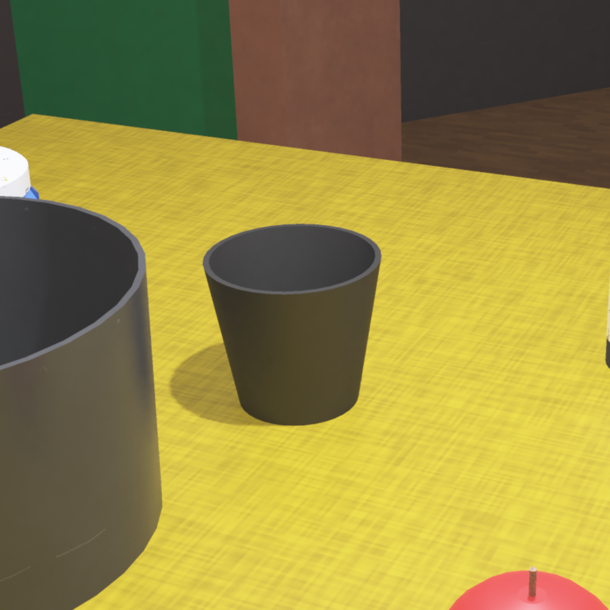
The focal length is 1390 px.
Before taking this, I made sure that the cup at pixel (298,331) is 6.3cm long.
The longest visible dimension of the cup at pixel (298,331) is 6.3cm.
